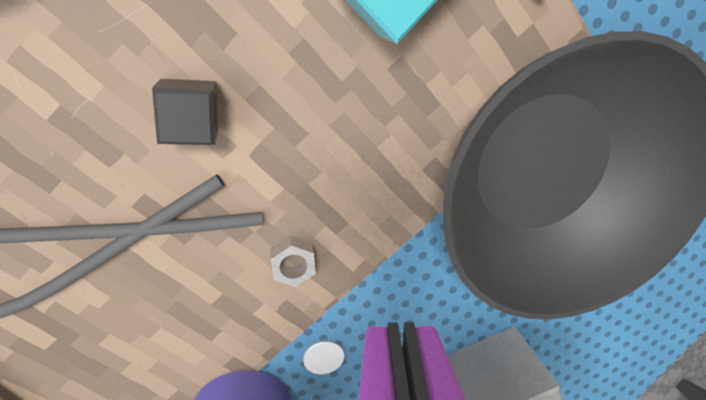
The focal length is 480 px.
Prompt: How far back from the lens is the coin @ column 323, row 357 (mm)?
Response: 254 millimetres

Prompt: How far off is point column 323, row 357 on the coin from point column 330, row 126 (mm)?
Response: 126 millimetres

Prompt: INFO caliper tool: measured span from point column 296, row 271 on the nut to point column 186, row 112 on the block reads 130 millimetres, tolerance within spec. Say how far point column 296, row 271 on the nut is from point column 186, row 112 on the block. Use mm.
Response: 130 millimetres

